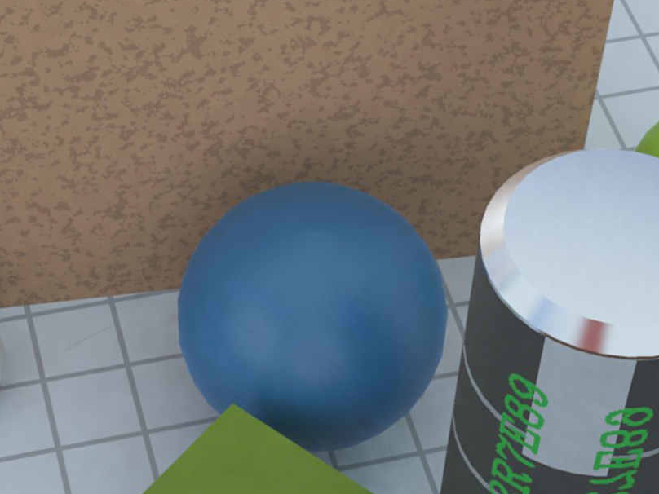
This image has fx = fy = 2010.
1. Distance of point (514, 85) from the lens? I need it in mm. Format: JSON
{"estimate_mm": 508}
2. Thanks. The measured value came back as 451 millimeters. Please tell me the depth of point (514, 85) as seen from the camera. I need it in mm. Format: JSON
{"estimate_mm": 451}
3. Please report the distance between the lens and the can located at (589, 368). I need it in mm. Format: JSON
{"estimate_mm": 331}
